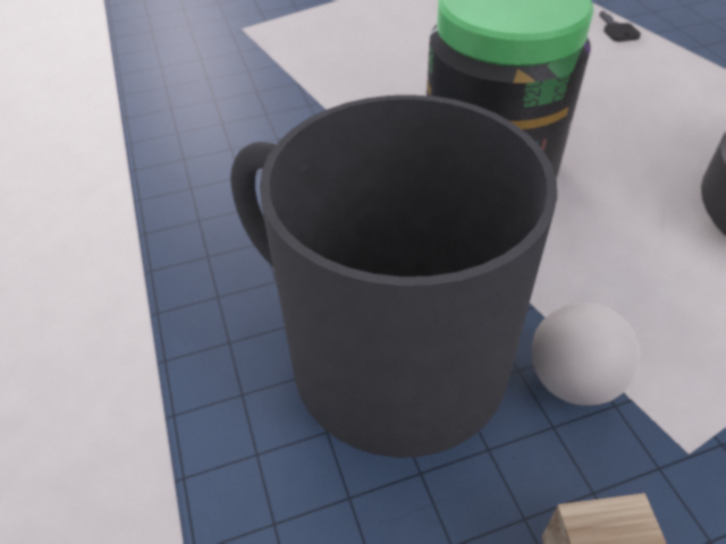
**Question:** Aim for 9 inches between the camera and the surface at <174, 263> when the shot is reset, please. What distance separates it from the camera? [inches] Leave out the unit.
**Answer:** 12.2

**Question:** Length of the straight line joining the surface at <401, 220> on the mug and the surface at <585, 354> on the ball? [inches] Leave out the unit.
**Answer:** 3.6

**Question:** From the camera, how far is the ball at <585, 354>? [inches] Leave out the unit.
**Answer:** 8.9

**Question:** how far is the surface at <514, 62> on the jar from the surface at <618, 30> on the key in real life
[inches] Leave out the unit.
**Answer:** 9.2

